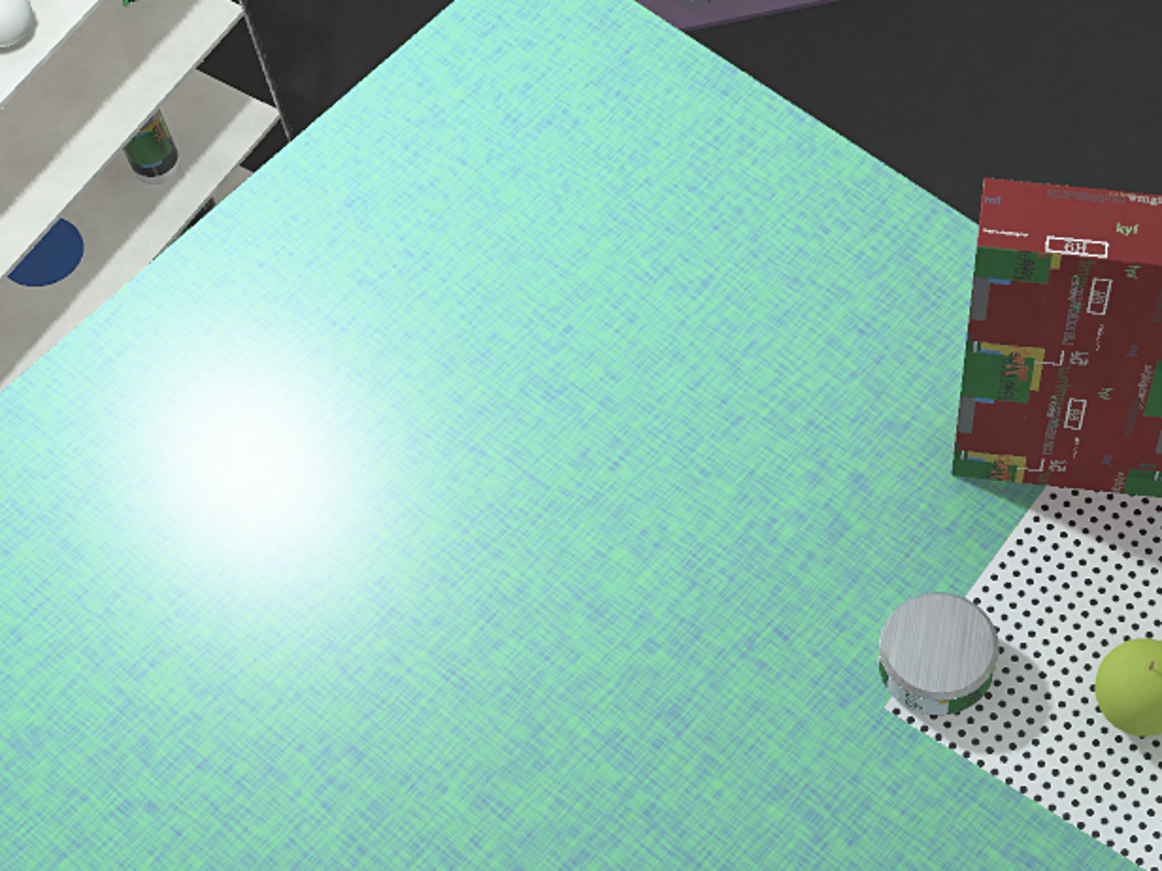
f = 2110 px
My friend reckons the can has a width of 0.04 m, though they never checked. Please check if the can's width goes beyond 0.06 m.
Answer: yes
